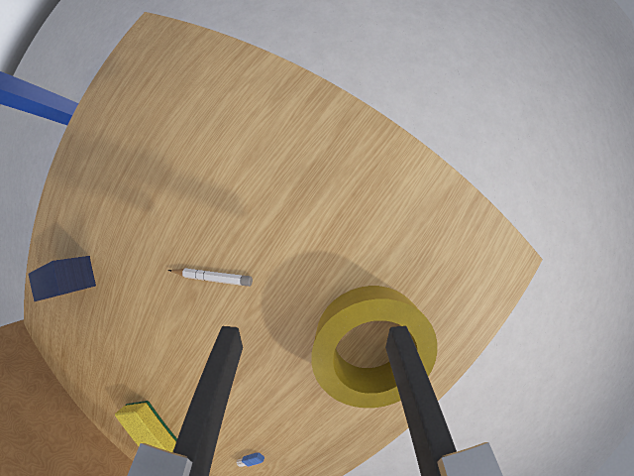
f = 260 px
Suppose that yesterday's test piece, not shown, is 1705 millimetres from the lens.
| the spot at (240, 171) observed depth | 255 millimetres |
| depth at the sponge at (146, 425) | 249 millimetres |
